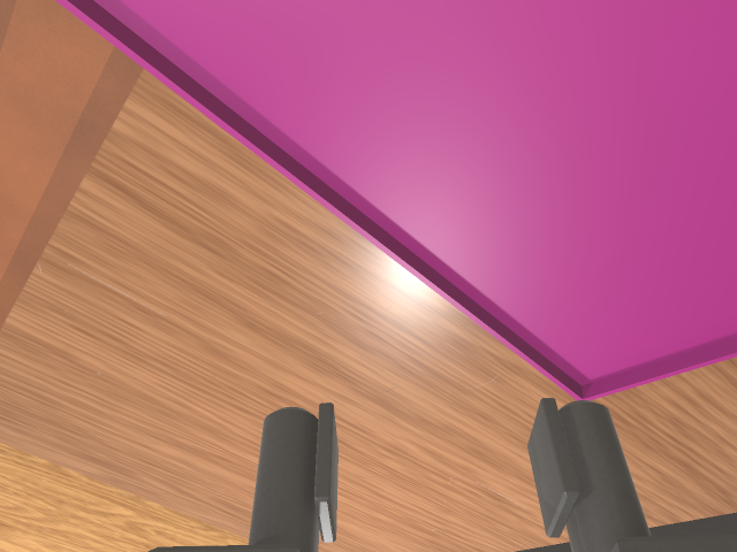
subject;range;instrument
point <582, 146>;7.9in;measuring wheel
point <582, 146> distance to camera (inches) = 7.9
